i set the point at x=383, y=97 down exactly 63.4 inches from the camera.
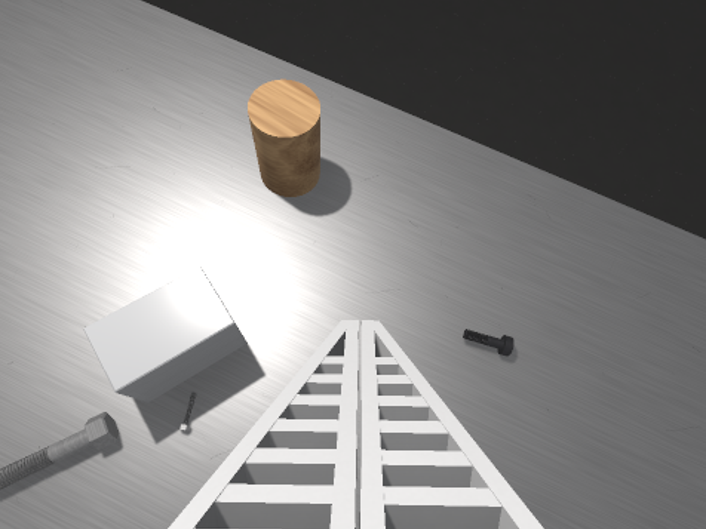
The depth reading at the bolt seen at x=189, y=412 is 12.6 inches.
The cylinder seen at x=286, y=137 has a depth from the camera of 13.1 inches.
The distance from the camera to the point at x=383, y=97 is 63.4 inches.
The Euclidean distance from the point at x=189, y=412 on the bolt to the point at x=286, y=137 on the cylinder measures 8.5 inches.
